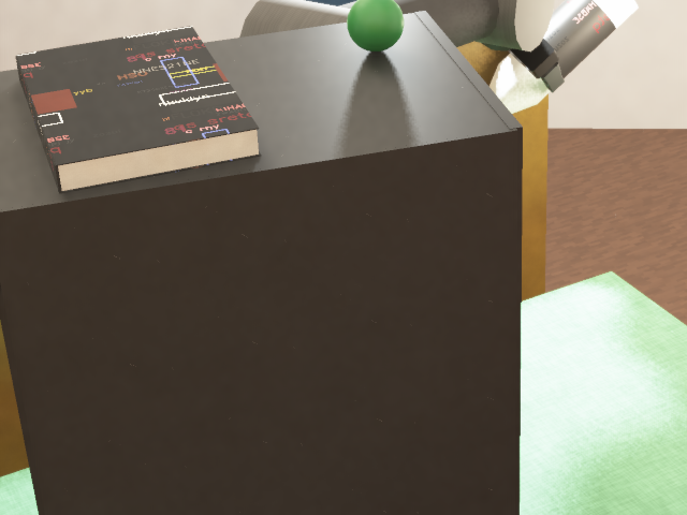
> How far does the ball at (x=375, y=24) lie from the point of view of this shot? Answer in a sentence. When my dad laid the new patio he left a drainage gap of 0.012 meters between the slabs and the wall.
It's 1.4 meters away.
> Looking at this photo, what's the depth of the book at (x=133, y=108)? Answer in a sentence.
It's about 1.3 meters away.
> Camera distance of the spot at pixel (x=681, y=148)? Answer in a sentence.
It's 4.5 meters away.
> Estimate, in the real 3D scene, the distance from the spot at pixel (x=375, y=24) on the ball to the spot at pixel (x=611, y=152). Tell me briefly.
Somewhere around 3.2 meters.
